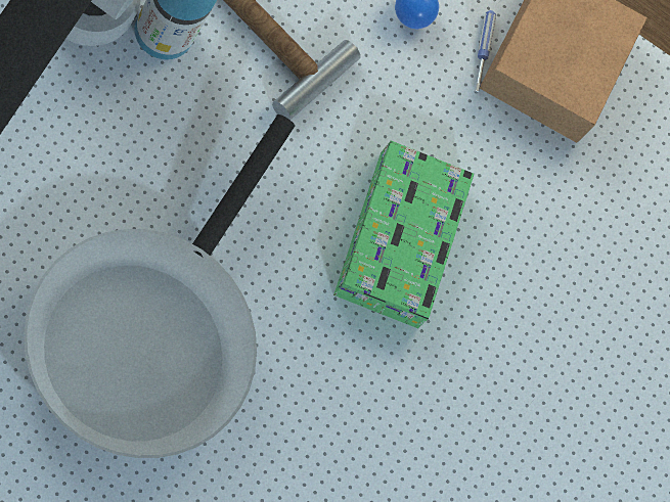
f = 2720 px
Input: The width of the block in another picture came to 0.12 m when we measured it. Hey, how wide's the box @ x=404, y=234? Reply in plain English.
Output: Measured across, the box @ x=404, y=234 comes to 0.1 m.
